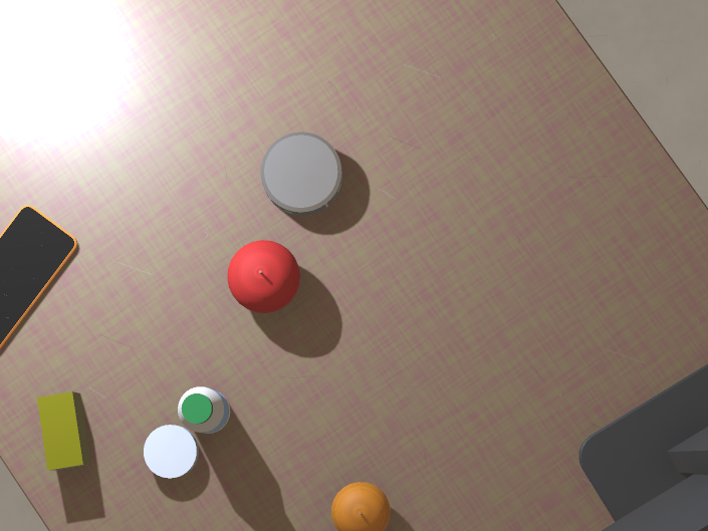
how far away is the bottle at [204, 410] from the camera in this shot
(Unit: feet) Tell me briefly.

The bottle at [204, 410] sits 5.3 feet from the camera.

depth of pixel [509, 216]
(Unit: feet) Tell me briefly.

The distance from the camera to pixel [509, 216] is 5.7 feet.

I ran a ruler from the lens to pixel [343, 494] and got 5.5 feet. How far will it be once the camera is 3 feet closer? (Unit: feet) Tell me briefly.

It works out to 2.5 feet.

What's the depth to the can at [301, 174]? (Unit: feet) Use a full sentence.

The distance from the camera to the can at [301, 174] is 5.7 feet.

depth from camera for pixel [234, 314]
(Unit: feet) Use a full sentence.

Seen from the camera, pixel [234, 314] lies at a depth of 5.7 feet.

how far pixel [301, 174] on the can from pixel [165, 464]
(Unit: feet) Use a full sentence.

A straight line from pixel [301, 174] on the can to pixel [165, 464] would be 1.1 feet long.

